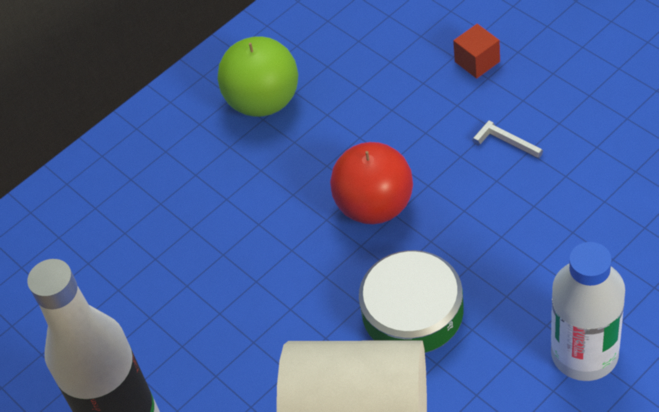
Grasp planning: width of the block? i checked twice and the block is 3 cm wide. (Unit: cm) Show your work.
True size = 3.0 cm, as given
Answer: 3.0 cm
